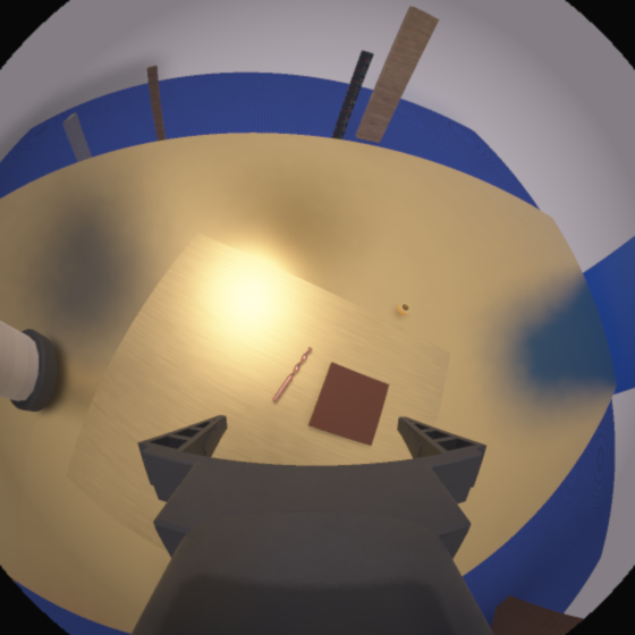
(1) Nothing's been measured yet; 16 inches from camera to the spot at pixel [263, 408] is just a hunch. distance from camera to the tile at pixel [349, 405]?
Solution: About 8.4 inches.
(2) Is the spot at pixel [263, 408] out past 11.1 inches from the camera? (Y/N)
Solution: N.
